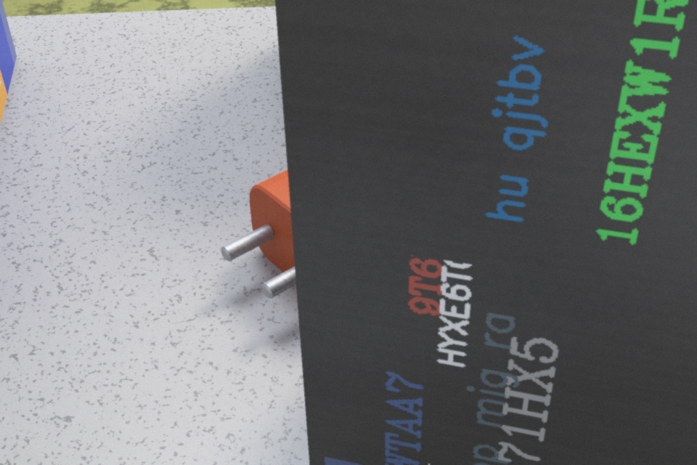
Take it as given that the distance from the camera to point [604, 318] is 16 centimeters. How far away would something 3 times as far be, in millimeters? 480 mm.
